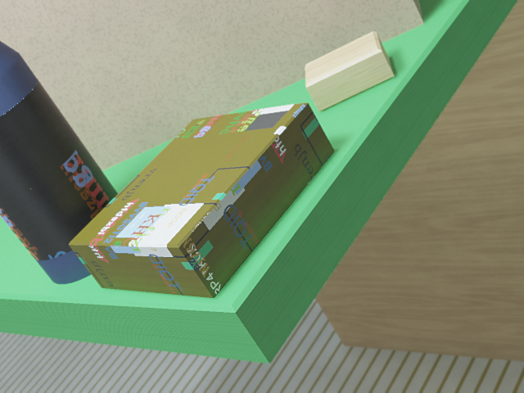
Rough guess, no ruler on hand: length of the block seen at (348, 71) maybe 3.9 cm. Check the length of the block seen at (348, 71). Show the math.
Depth ≈ 38.8 cm
Endpoints: (308, 91), (386, 53)
Apparent size = √((386 − 308)² + (91 − 53)²) = 87 px
Focal length ≈ 850 px
Physical size = depth × apparent size / focal length = 38.8 × 87 / 850 = 4.0 cm
